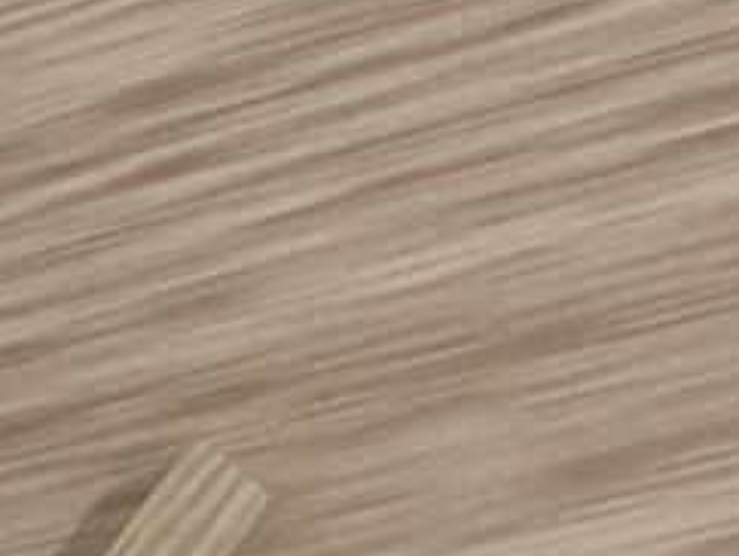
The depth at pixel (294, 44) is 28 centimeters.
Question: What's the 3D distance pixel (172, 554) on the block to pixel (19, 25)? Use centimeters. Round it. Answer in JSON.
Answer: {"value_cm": 15}

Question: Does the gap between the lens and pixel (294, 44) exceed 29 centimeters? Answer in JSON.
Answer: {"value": false}

